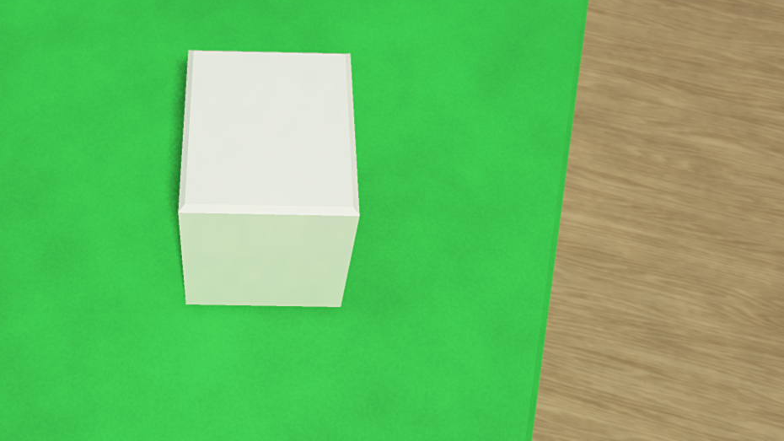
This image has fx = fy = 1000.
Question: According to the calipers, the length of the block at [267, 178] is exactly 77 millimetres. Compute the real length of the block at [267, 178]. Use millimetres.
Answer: 77

